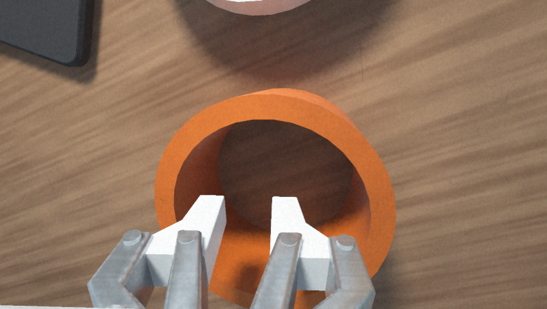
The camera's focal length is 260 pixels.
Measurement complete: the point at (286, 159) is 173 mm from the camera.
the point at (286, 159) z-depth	173 mm
